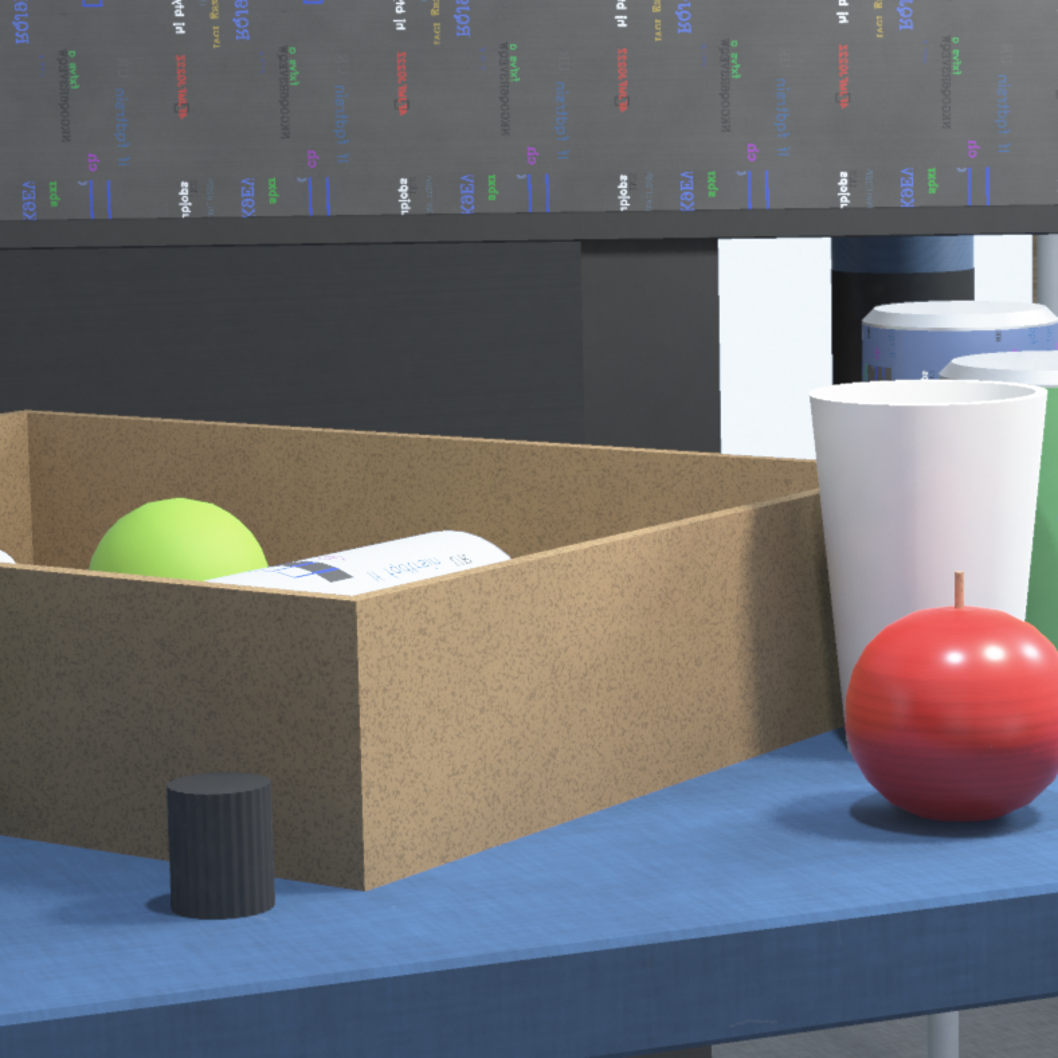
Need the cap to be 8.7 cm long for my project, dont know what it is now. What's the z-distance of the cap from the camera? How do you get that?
Actual size ≈ 3.6 cm
Edges: (218, 772), (223, 918)
Apparent size = √((223 − 218)² + (918 − 772)²) = 146 px
Focal length ≈ 3440 px
Distance = focal length × actual size / apparent size = 3440 × 3.6 / 146 = 84.8 cm
